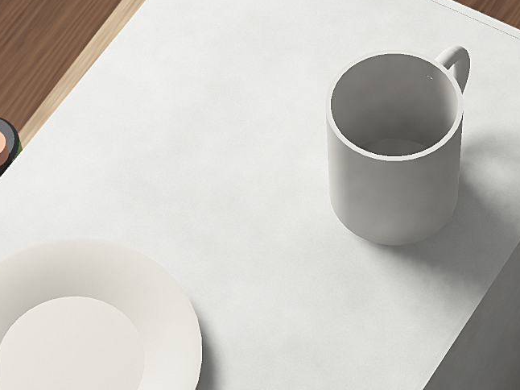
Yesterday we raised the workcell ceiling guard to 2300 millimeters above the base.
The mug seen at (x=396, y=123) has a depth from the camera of 1122 millimeters.
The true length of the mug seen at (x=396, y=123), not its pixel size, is 119 millimeters.
